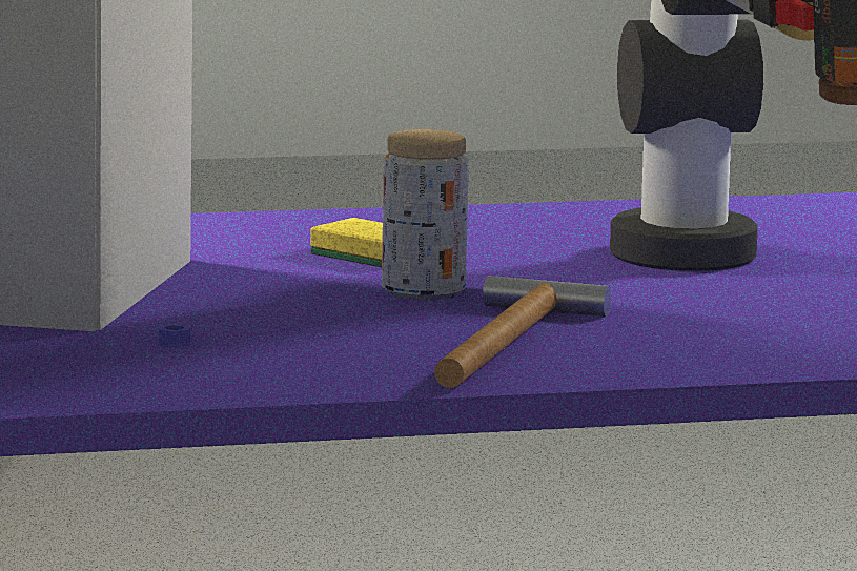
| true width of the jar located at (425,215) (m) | 0.07 |
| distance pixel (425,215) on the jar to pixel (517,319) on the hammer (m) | 0.18 |
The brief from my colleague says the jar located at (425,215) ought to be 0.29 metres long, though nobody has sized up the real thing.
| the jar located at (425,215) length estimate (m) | 0.15 |
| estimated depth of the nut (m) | 3 |
